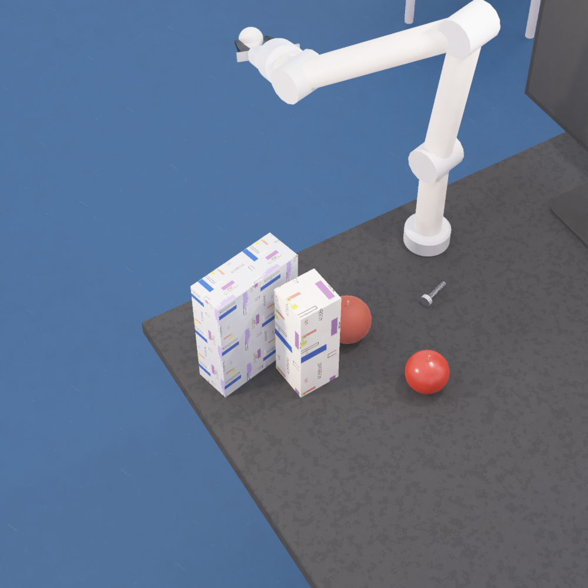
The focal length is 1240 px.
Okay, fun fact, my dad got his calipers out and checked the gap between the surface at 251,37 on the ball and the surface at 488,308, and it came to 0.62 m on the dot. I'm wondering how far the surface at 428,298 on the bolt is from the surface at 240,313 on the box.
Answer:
Taking depth into account, the surface at 240,313 on the box and the surface at 428,298 on the bolt are 0.37 m apart.
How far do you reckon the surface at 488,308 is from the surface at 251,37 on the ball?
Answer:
Measured in 3D, the distance from the surface at 251,37 on the ball to the surface at 488,308 is 0.62 m.
